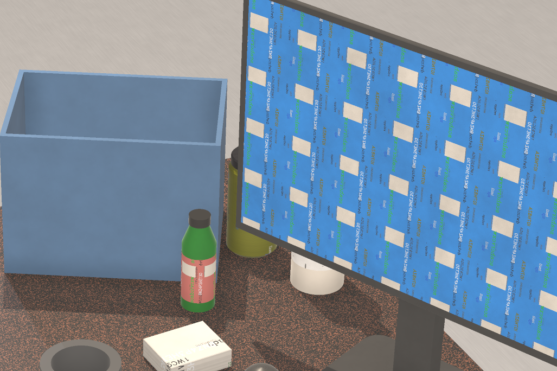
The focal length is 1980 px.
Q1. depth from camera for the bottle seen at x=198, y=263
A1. 2.67 m

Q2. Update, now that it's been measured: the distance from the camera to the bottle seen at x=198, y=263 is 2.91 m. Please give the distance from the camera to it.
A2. 2.91 m

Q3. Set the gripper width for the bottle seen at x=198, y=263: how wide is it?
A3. 0.05 m

